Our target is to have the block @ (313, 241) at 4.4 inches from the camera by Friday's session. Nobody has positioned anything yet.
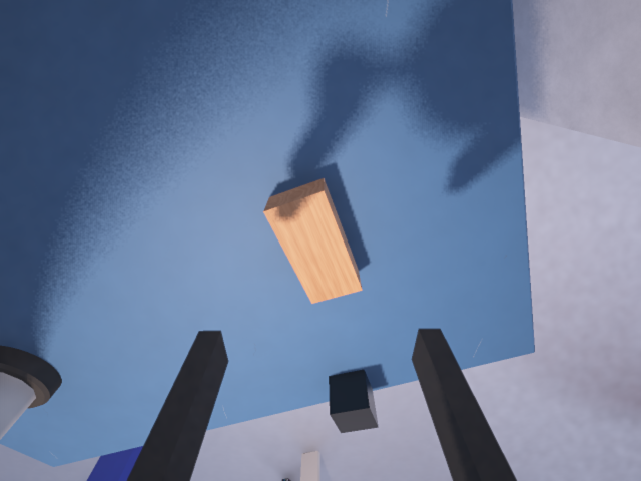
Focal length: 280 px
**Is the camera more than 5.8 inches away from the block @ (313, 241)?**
yes

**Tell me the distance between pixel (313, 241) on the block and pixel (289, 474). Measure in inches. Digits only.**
112.1

